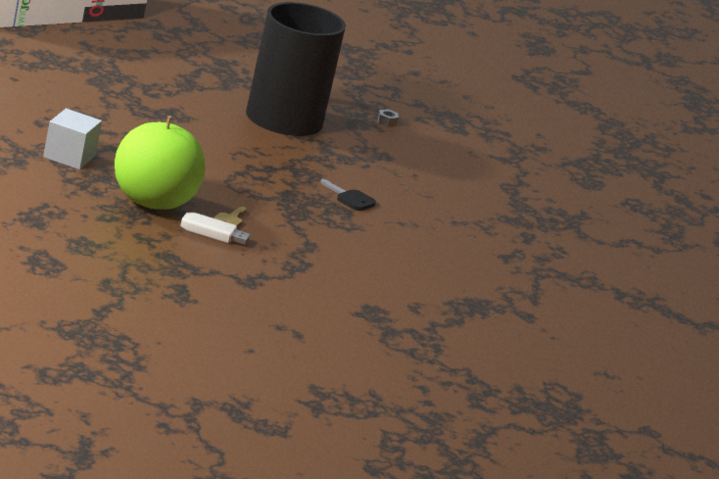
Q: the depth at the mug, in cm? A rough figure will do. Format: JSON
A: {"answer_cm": 232}
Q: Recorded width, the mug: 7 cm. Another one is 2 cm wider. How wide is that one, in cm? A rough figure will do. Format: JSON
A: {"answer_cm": 9}
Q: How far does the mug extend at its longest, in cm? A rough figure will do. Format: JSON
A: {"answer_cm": 12}
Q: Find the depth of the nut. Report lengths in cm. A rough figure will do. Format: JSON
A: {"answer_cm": 258}
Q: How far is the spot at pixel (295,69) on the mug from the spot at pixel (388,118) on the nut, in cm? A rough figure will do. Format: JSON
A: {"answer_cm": 13}
